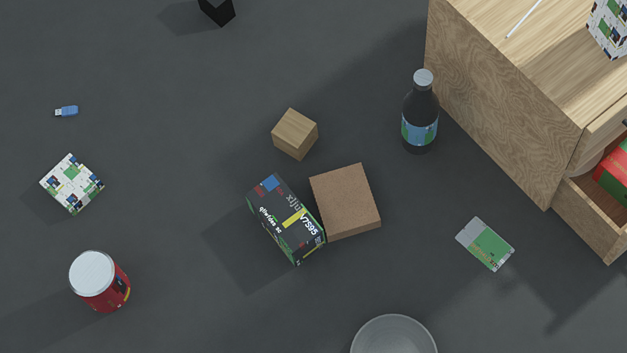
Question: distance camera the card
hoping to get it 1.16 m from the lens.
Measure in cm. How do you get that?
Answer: True size: about 5.1 cm
Edges: (474, 255), (494, 232)
Size in pixels = sqrt((494 - 474)^2 + (255 - 232)^2) = 30 px
Focal length: about 920 px
Distance = focal length * true size / size in pixels = 920 * 5.1 / 30 = 156.4 cm
